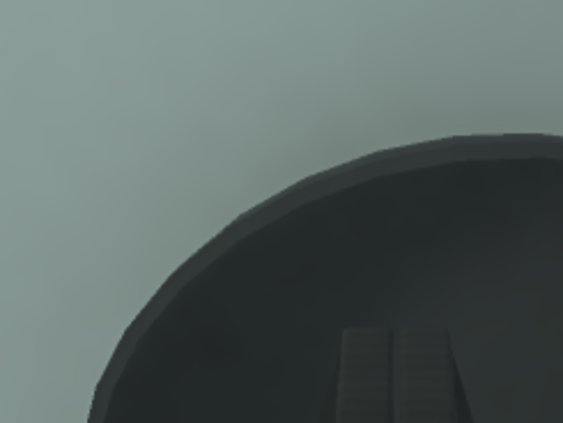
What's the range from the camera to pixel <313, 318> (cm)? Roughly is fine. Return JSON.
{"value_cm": 23}
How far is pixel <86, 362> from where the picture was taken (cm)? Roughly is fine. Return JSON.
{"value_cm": 25}
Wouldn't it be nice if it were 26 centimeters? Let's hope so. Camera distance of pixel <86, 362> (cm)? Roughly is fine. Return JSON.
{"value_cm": 25}
